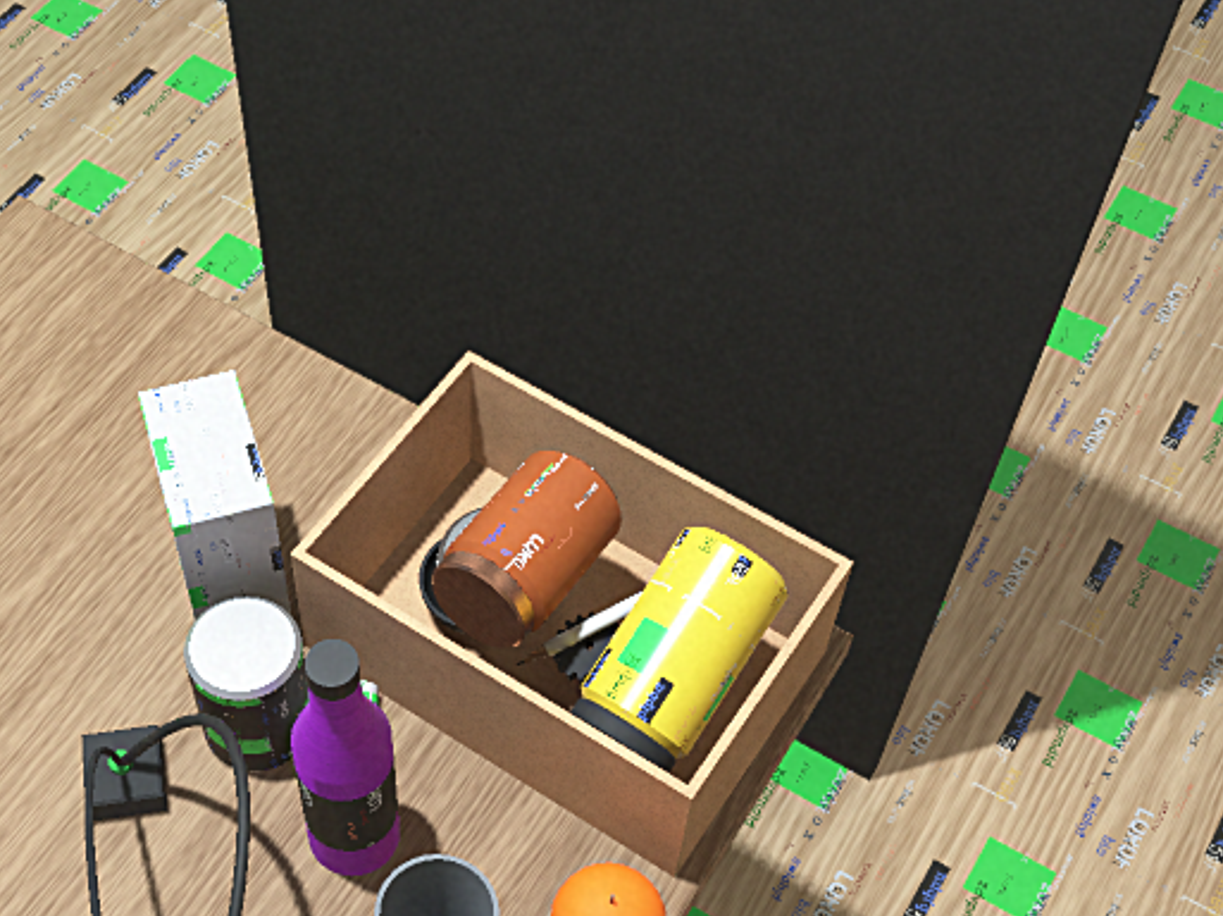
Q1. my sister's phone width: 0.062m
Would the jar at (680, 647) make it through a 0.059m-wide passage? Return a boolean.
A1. false

